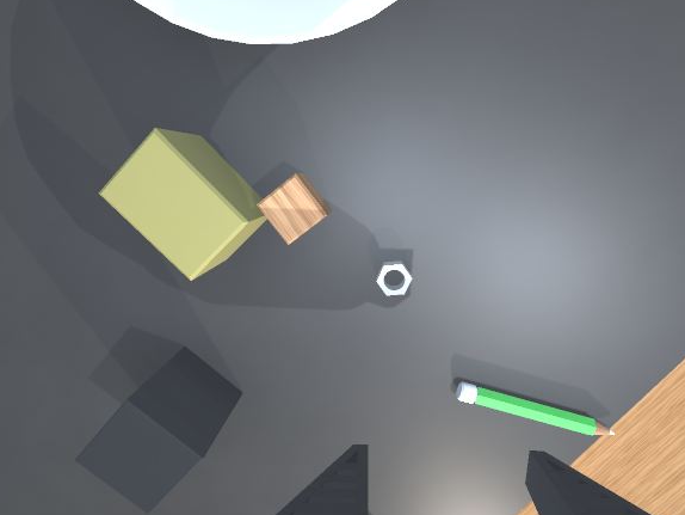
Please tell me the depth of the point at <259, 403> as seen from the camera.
It's about 24.6 centimeters away.
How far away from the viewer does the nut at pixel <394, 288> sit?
Close to 21.8 centimeters.
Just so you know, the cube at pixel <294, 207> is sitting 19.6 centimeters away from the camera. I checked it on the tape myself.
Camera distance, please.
19.6 centimeters from the camera.
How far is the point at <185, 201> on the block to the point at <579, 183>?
18.5 centimeters
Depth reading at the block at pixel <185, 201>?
That's 17.6 centimeters.
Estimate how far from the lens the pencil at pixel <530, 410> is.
It's 22.2 centimeters away.
